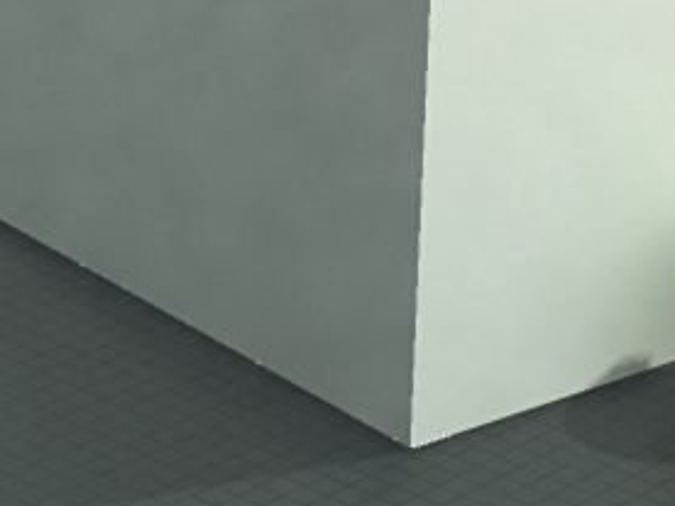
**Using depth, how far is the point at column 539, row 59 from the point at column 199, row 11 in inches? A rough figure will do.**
5

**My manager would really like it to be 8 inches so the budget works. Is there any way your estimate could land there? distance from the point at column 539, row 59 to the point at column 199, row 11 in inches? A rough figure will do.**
5

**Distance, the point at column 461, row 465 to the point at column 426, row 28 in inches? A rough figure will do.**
5

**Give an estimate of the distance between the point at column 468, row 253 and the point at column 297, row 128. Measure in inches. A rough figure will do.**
3

